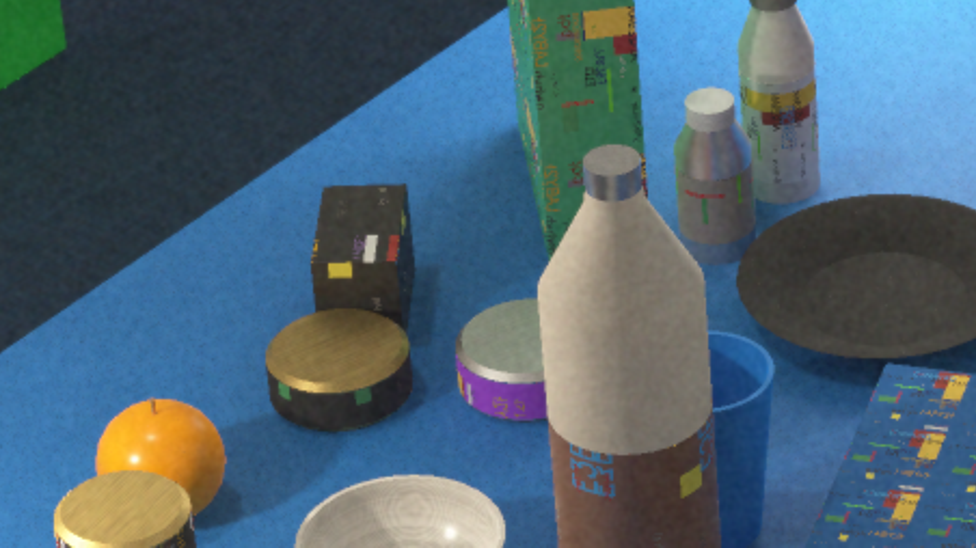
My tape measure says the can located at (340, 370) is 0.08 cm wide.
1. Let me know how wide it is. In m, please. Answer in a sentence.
Roughly 0.08 m. The 0.08 cm figure must have the wrong number or unit.
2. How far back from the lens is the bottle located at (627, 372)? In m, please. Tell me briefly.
Around 2.58 m.
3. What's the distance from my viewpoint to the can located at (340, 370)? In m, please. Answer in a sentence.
The depth is 2.9 m.
